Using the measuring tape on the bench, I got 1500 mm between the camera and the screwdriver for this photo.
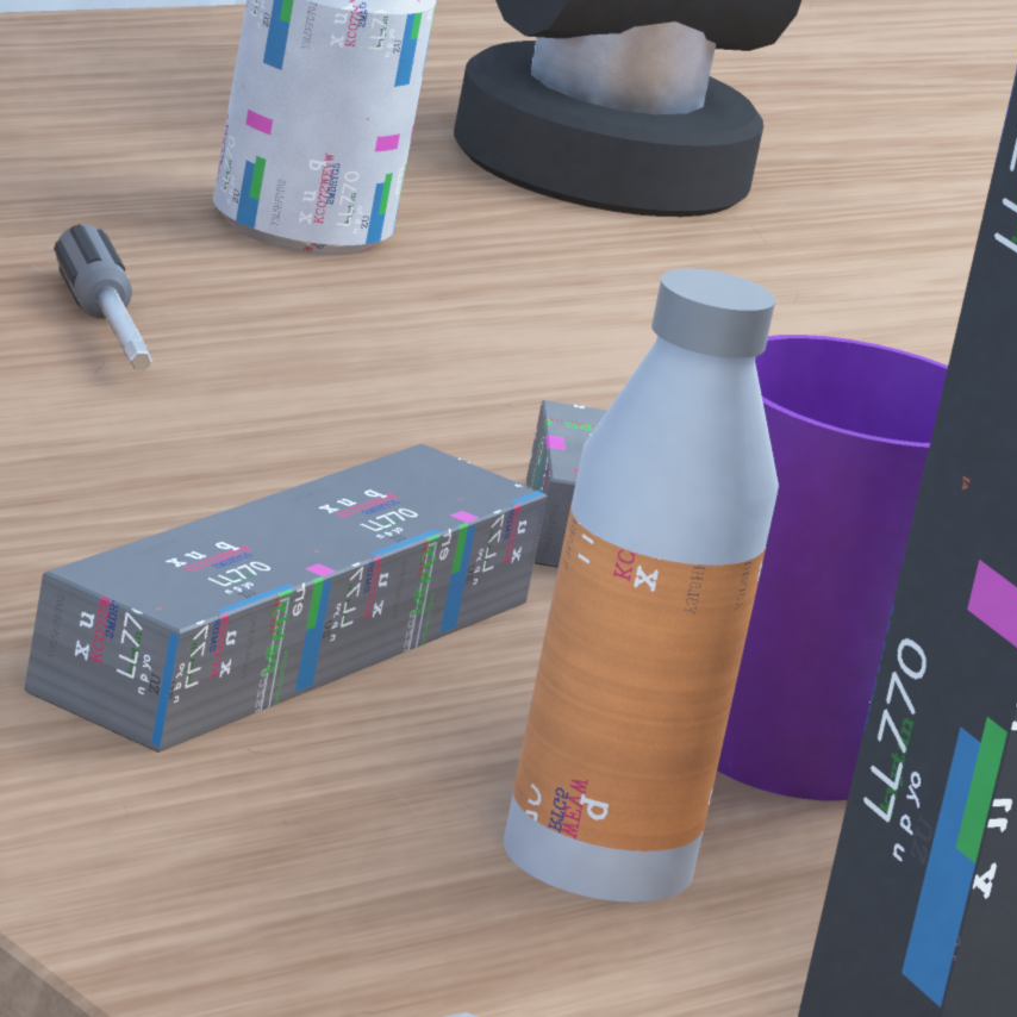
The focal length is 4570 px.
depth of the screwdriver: 1500 mm
